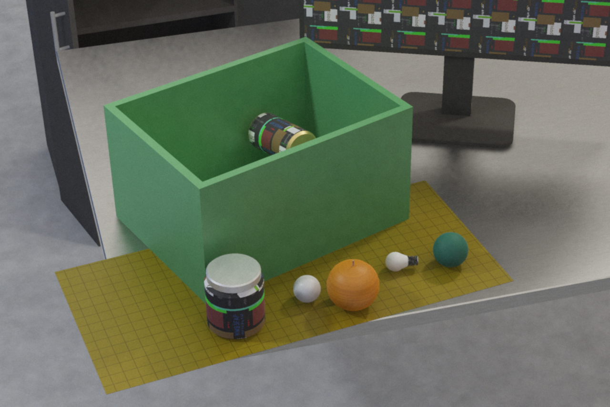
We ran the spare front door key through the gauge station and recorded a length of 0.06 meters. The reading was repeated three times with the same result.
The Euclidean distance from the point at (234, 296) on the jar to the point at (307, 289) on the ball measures 0.14 meters.
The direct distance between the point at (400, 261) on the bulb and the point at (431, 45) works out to 0.5 meters.
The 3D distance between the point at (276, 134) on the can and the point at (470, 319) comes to 1.18 meters.
